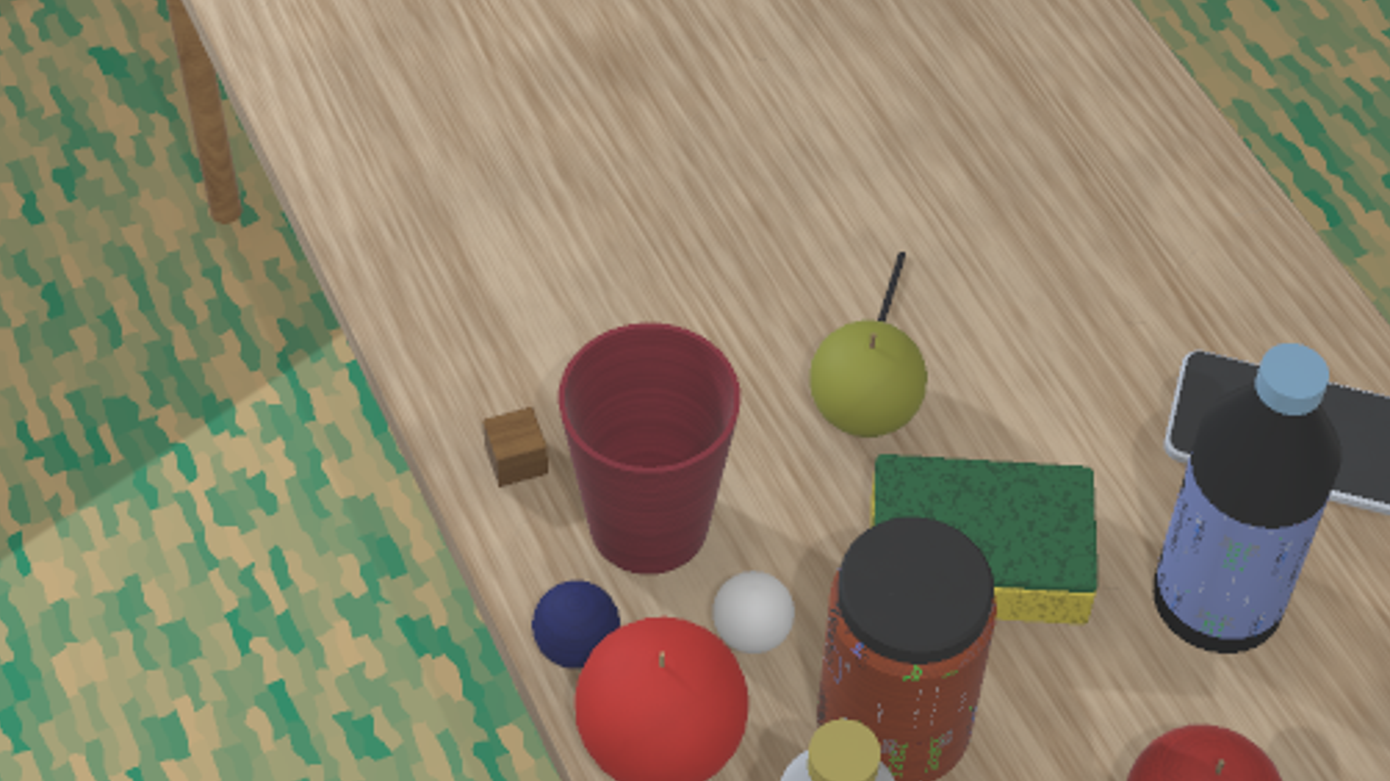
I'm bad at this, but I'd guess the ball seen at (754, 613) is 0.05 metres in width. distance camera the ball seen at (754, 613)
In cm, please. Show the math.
Physical size ≈ 3.8 cm
Opposite edges: (725, 584), (782, 641)
Apparent size = sqrt((782 - 725)^2 + (641 - 584)^2) = 81 px
Focal length ≈ 2580 px
Depth = focal length * physical size / apparent size = 2580 * 3.8 / 81 = 121.0 cm
